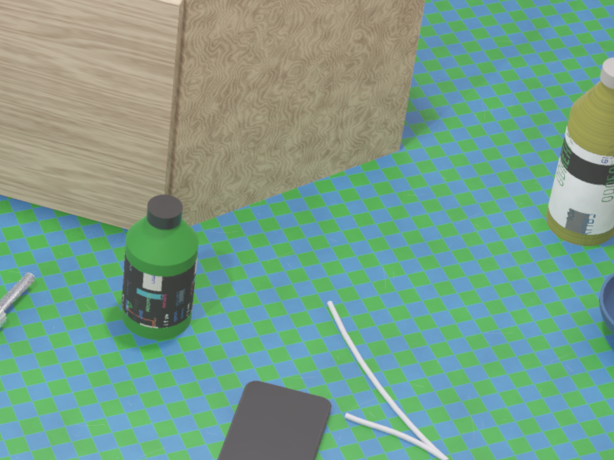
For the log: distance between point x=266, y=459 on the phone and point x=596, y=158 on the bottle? 1.4 ft
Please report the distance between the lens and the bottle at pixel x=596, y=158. 6.8 ft
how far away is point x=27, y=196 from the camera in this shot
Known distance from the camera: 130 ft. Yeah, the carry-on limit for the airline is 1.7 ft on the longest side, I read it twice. About 6.9 ft, going by the photo. Is 130 ft a typo?
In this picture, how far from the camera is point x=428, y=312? 6.7 ft
